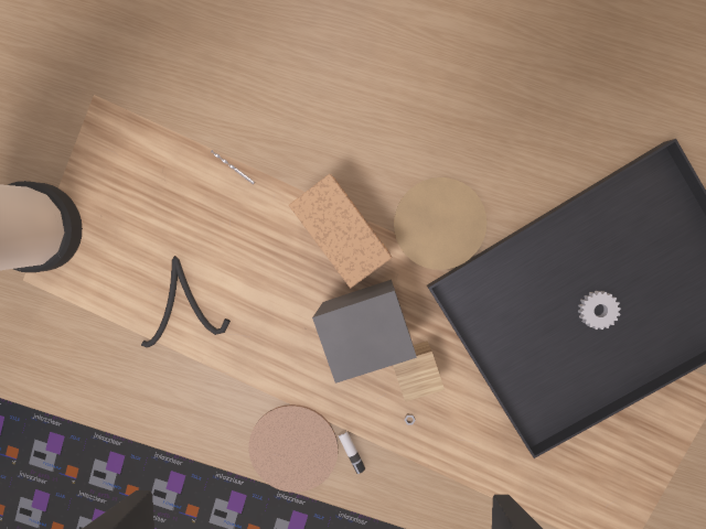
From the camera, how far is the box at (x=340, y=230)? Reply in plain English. I'd estimate 40.3 centimetres.
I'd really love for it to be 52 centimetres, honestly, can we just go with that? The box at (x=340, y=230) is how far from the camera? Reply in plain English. 40.3 centimetres.
